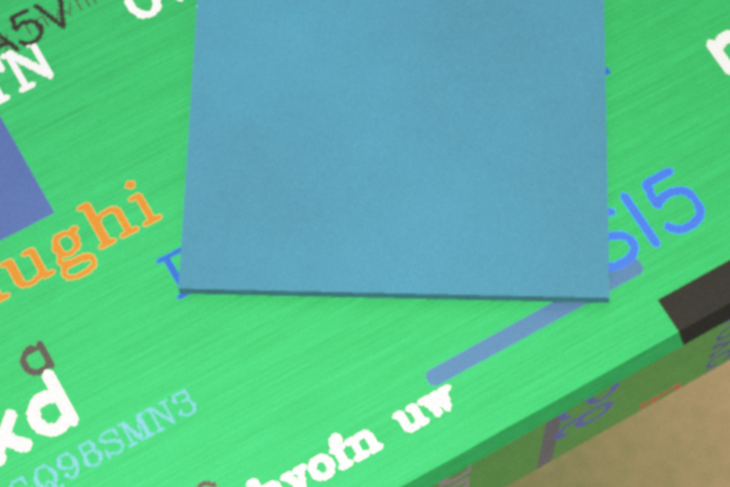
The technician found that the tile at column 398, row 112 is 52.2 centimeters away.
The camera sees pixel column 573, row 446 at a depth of 53 centimeters.
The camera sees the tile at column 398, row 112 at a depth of 52.2 centimeters.
